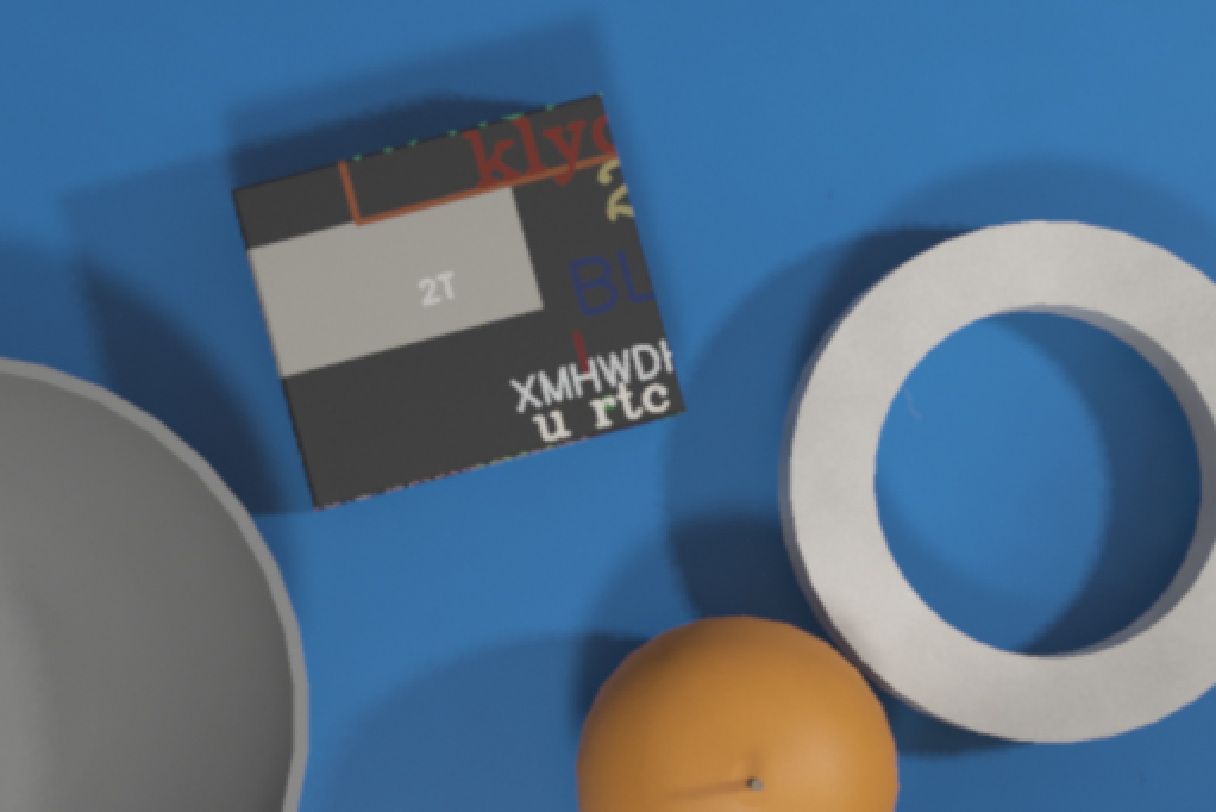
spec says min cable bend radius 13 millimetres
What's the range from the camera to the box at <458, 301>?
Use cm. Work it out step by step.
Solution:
True span ≈ 8.2 cm
Edges: (271, 351), (641, 252)
Span in pixels = sqrt((641 - 271)^2 + (351 - 252)^2) = 383 px
Focal length ≈ 4240 px
Depth = focal length * true span / span in pixels = 4240 * 8.2 / 383 = 90.8 cm
